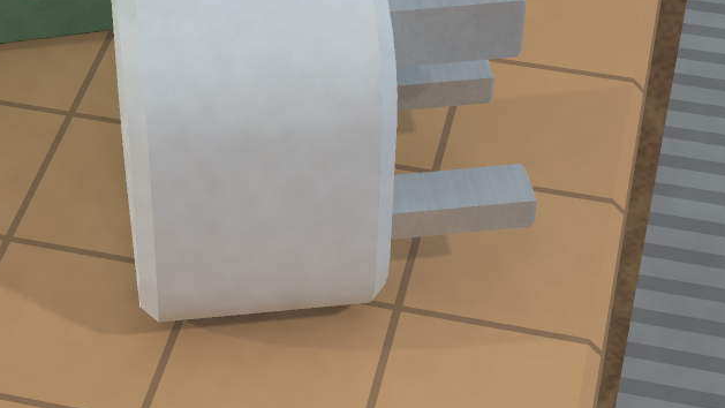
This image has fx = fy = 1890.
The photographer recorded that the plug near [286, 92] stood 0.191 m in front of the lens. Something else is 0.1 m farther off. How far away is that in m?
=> 0.291 m.
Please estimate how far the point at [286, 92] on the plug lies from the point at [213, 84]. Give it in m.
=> Approx. 0.007 m.
